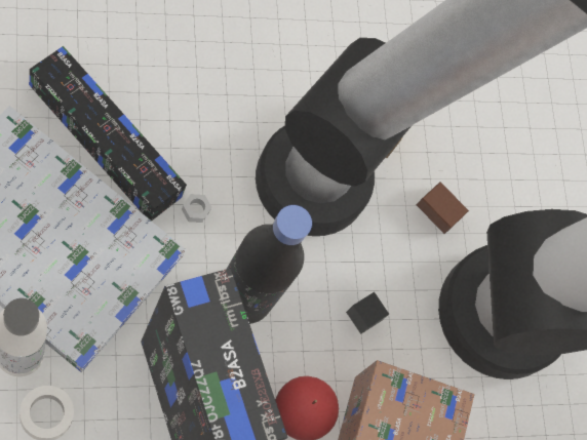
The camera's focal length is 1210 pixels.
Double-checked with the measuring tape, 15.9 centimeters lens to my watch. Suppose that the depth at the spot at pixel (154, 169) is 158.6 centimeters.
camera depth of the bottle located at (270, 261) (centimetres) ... 139.6
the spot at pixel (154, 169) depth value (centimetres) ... 158.6
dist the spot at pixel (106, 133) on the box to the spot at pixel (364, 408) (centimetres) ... 49.1
